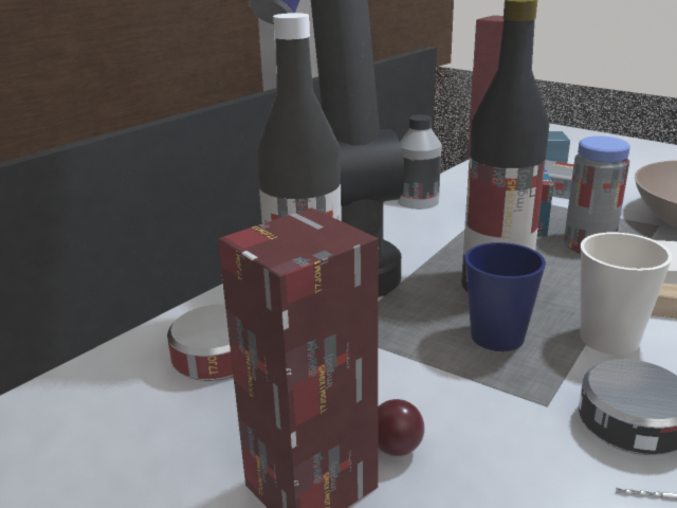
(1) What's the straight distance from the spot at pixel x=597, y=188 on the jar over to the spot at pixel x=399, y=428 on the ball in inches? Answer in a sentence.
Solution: The distance is about 16.7 inches.
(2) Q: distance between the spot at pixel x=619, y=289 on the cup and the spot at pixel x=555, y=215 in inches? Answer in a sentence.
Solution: It comes to 13.6 inches.
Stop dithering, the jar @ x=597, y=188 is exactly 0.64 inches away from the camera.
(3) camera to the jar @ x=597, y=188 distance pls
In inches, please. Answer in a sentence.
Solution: That 0.64 inches doesn't fit this picture. I'd estimate 31 inches.
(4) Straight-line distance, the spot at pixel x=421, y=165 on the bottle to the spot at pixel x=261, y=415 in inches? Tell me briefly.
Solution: About 22.3 inches, straight-line.
